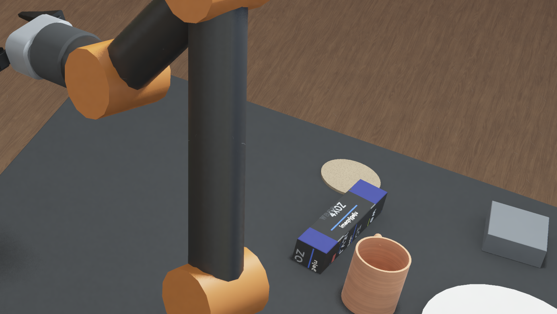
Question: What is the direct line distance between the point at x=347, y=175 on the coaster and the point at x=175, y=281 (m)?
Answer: Roughly 0.58 m.

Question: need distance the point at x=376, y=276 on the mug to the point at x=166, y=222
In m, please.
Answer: approx 0.32 m

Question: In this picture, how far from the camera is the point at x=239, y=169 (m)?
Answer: Somewhere near 1.64 m.

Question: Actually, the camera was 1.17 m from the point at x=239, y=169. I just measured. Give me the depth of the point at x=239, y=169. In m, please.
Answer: 1.17 m from the camera.

